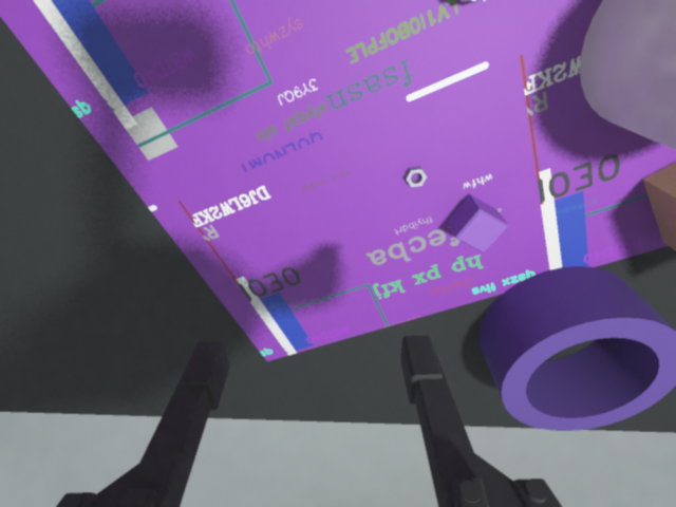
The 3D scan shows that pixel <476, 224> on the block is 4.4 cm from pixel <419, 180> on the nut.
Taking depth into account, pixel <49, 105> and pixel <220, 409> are 29.2 cm apart.
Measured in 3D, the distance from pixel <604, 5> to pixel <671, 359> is 21.9 cm.
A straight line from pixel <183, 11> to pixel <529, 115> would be 19.4 cm long.
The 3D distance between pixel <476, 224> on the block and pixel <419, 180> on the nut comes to 4.4 cm.
